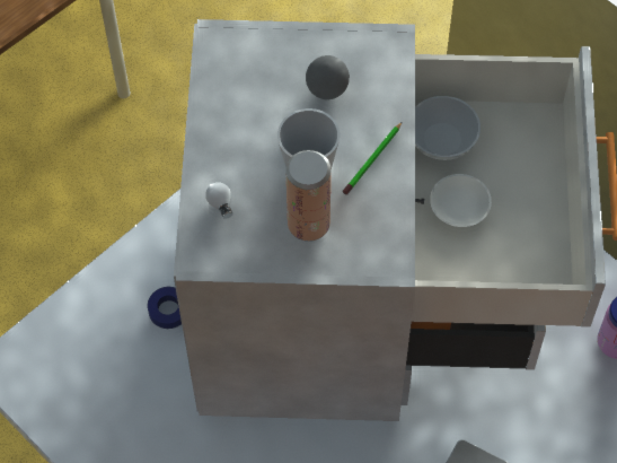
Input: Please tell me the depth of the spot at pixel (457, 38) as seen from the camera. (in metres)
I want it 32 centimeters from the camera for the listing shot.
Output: 2.9 meters
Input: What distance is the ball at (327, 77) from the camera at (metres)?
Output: 1.99 meters
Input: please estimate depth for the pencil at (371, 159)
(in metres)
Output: 1.98 meters
